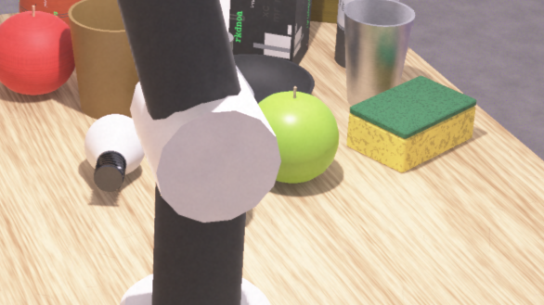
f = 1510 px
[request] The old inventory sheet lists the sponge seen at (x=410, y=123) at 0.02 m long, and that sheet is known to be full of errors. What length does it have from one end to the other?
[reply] approximately 0.12 m
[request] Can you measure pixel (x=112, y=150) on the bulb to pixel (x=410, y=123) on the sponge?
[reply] approximately 0.27 m
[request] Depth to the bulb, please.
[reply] approximately 1.27 m
